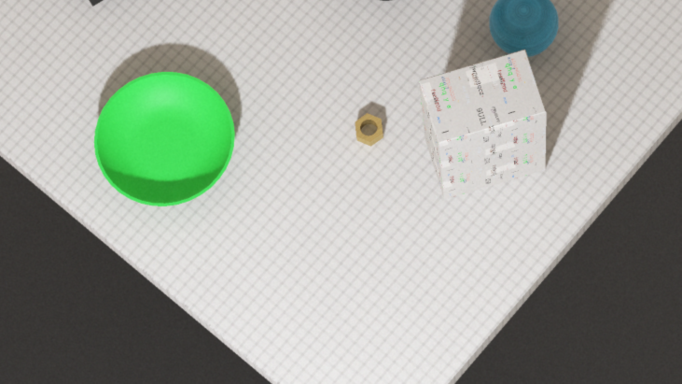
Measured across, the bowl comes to 13 centimeters.
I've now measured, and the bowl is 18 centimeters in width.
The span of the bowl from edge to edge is 18 centimeters.
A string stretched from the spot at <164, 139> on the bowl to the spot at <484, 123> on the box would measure 48 centimeters.
